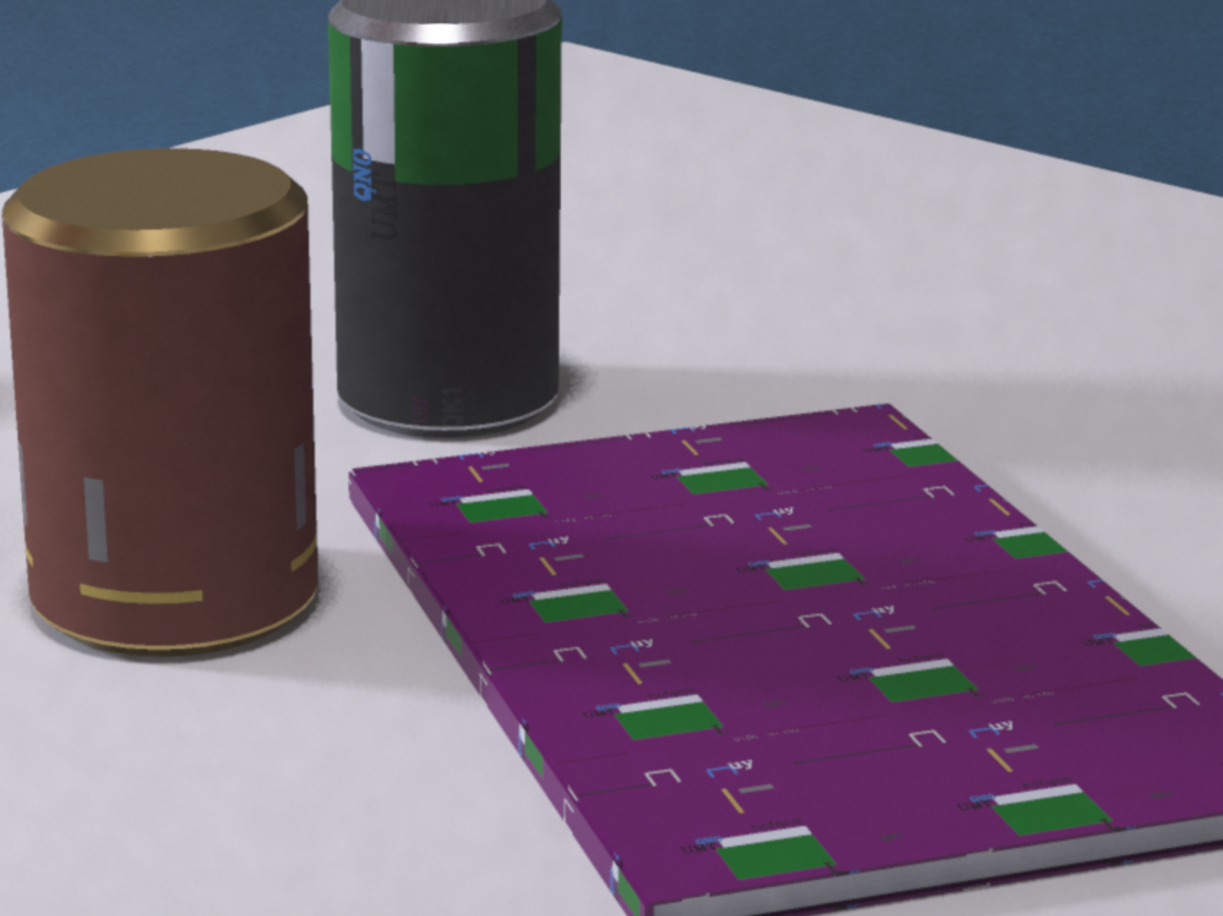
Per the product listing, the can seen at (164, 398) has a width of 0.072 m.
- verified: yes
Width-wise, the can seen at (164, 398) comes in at 0.072 m.
